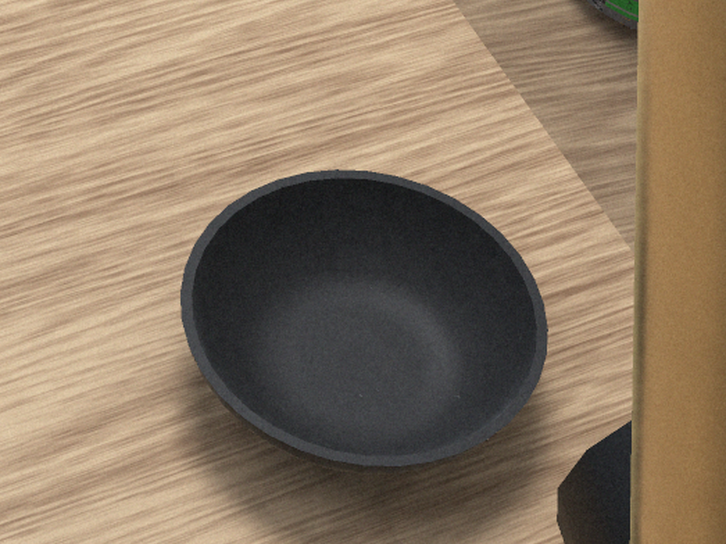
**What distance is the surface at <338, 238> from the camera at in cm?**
68

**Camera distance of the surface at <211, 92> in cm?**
72.3

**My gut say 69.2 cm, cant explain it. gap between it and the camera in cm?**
72.3

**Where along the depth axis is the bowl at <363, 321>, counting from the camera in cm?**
67.4

